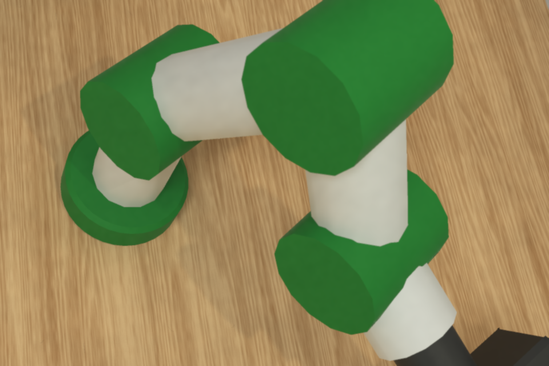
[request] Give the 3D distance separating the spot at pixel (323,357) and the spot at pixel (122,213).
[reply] 0.213 metres.
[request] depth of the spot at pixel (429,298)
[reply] 0.524 metres.
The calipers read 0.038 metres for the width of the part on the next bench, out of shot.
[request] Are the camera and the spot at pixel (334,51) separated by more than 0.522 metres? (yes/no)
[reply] No.
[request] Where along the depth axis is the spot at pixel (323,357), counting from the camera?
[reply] 0.715 metres.
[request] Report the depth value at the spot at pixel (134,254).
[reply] 0.693 metres.
